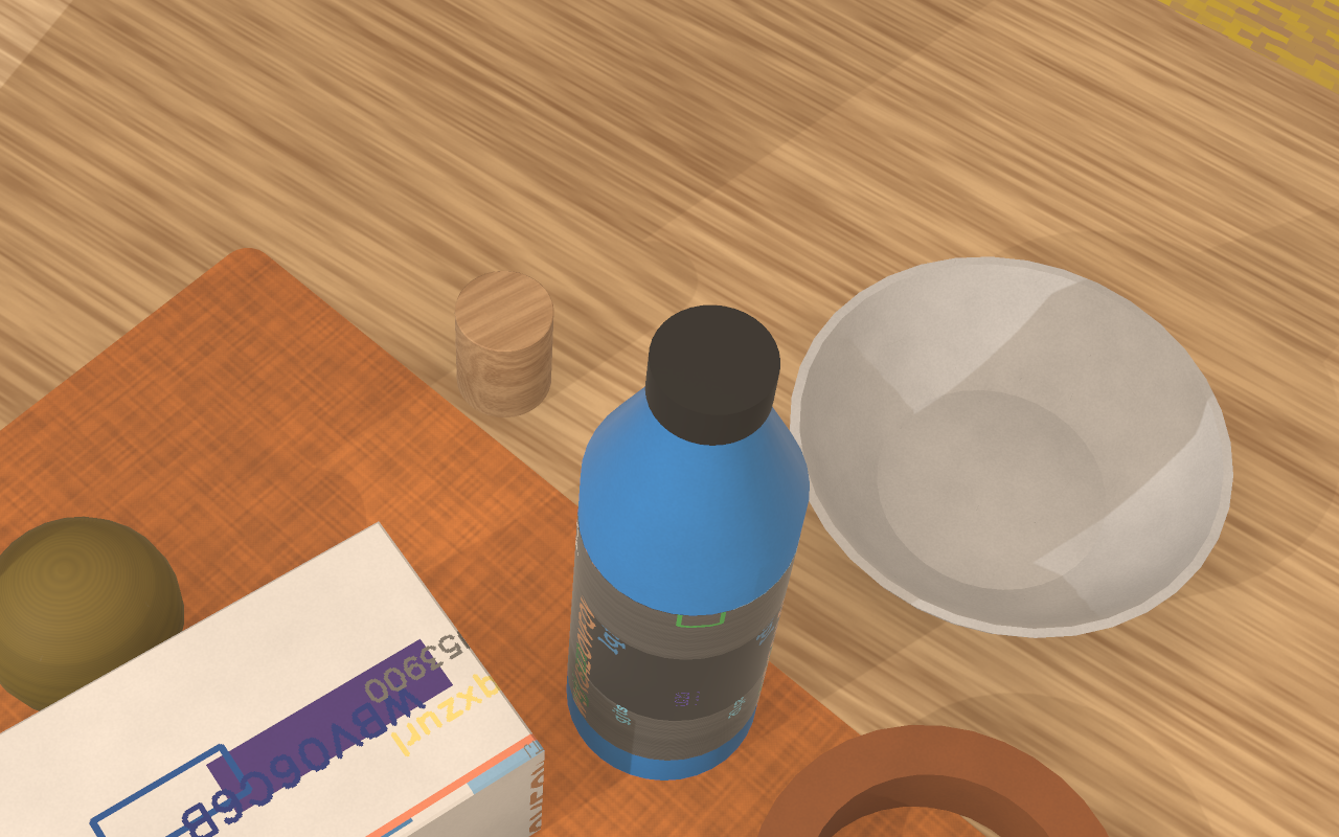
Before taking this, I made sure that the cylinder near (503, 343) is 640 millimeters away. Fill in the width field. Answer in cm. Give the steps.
Depth ≈ 64.0 cm (as stated)
Endpoints: (456, 344), (551, 344)
Apparent size = 551 − 456 = 95 px
Focal length ≈ 2070 px
Physical size = depth × apparent size ÷ focal length = 64.0 × 95 ÷ 2070 = 2.9 cm
